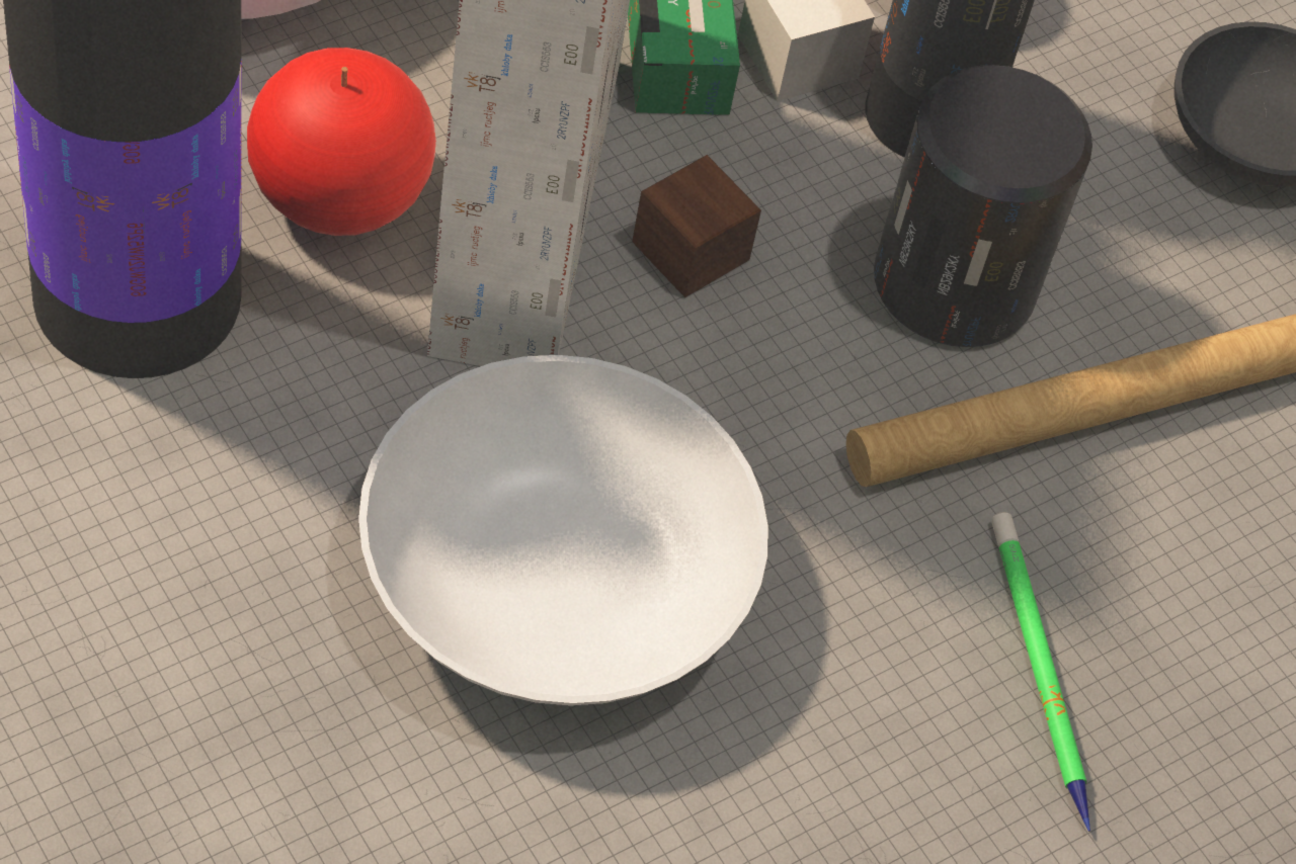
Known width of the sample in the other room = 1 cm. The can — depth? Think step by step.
Physical size ≈ 7.2 cm
Opposite edges: (899, 175), (1060, 236)
Size in pixels = sqrt((1060 - 899)^2 + (236 - 175)^2) = 172 px
Focal length ≈ 2910 px
Distance from the camera = focal length * physical size / size in pixels = 2910 * 7.2 / 172 = 121.8 cm
